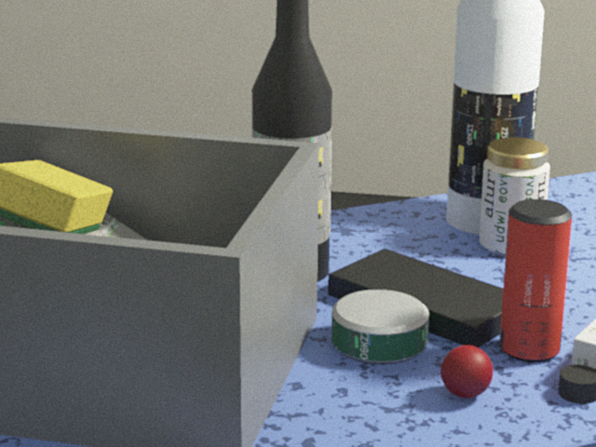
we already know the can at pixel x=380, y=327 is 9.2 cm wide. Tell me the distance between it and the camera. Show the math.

True size = 9.2 cm (given)
Edge pixels: (331, 326), (427, 326)
Size in the image = 427 − 331 = 96 px
Focal length ≈ 1380 px
Distance from the camera = focal length × true size ÷ size in the image = 1380 × 9.2 ÷ 96 = 132.2 cm
